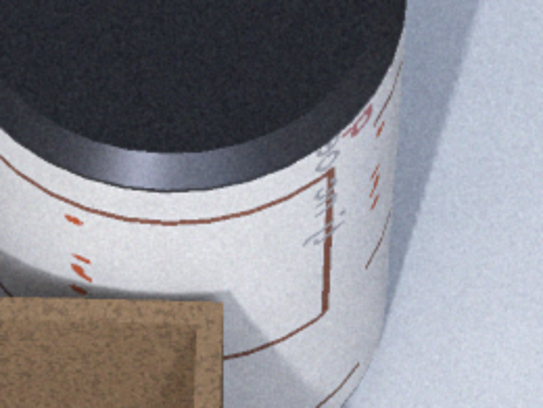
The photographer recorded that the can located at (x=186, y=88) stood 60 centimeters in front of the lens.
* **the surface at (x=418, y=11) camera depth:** 73.9 centimeters
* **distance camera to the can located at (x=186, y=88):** 60 centimeters
